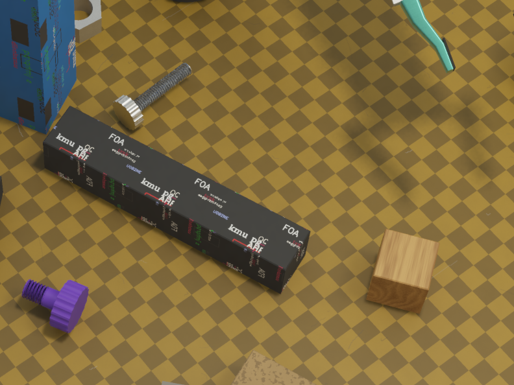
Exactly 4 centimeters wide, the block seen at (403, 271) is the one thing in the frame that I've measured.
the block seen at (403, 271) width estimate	4 centimeters
